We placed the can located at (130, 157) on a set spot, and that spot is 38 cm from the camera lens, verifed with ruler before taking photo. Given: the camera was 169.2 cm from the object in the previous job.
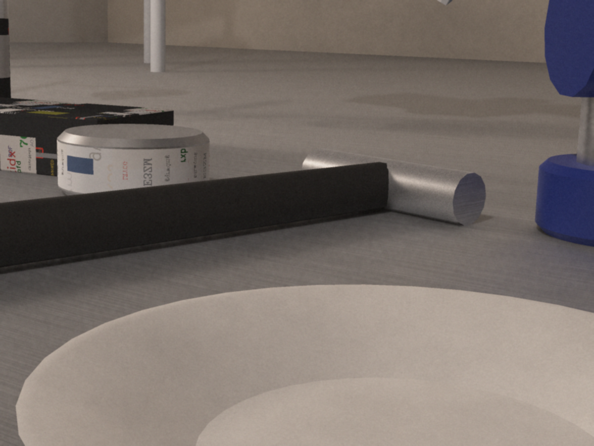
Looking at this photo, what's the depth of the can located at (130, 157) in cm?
38cm

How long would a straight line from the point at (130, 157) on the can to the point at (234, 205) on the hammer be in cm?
around 7.1cm

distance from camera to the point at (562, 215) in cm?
around 33.8cm

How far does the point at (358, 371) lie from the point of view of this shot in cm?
around 19.6cm

